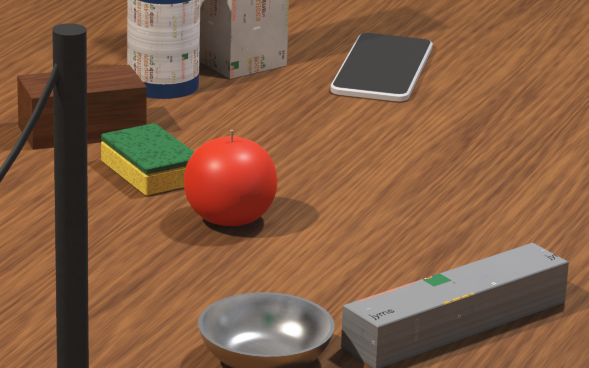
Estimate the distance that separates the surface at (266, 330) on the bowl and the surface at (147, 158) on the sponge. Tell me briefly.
About 1 foot.

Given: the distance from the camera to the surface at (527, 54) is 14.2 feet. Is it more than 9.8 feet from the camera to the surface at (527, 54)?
yes

